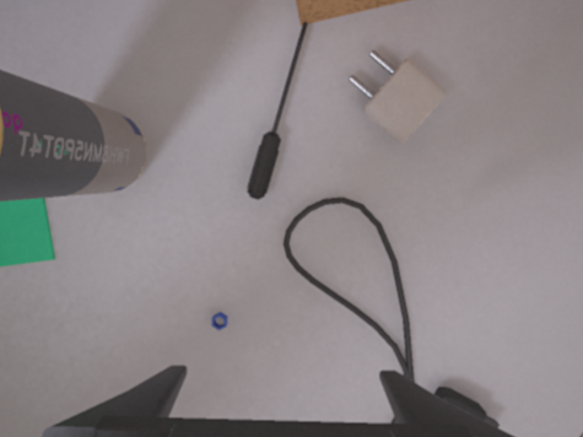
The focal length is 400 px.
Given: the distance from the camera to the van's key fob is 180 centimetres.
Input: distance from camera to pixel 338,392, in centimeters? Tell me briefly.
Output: It's 27 centimetres away.
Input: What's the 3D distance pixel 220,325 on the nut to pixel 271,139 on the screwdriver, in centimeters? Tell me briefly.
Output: Straight line: 12.6 centimetres.
